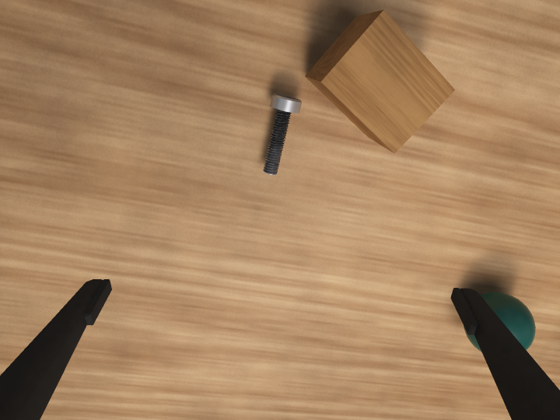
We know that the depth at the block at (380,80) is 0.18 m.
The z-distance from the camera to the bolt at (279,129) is 0.21 m.
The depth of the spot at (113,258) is 0.235 m.
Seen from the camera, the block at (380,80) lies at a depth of 0.18 m.
